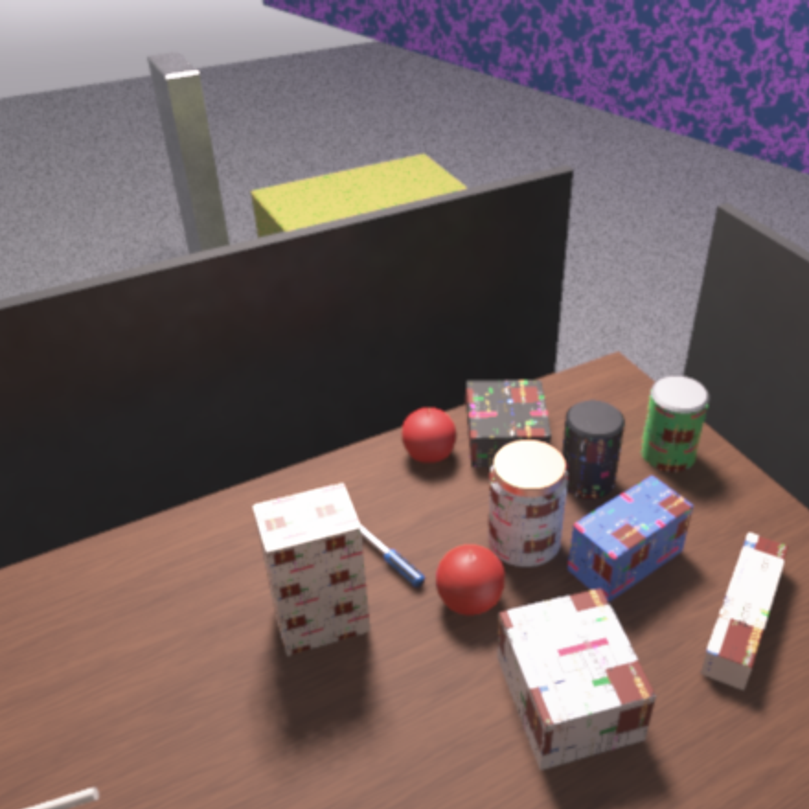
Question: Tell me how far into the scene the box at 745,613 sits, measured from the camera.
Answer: 998 mm or so.

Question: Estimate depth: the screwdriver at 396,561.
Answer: 1064 mm.

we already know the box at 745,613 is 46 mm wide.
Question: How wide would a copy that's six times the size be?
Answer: Going by the figure you gave, it's 276 mm.

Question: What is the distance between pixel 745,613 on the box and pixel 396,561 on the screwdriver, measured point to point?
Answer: It comes to 394 mm.

